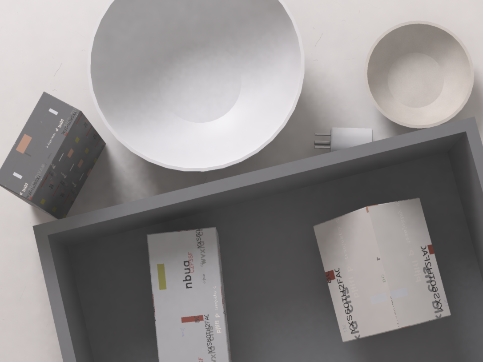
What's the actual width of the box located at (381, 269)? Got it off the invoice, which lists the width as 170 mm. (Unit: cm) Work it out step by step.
Physical size ~ 17.0 cm (from the question)
So the width is 17.0 cm.
